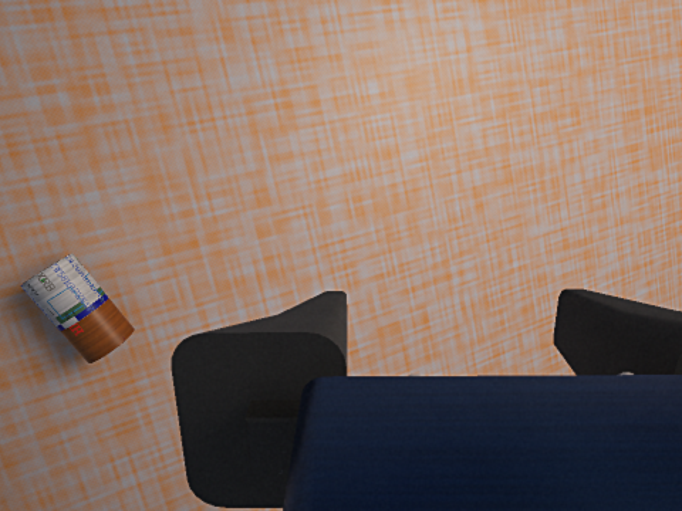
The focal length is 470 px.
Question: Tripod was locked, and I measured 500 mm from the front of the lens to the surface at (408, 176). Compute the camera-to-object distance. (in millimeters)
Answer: 500

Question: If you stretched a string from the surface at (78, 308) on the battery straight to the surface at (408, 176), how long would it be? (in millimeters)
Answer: 332

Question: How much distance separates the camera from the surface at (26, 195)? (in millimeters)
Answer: 376

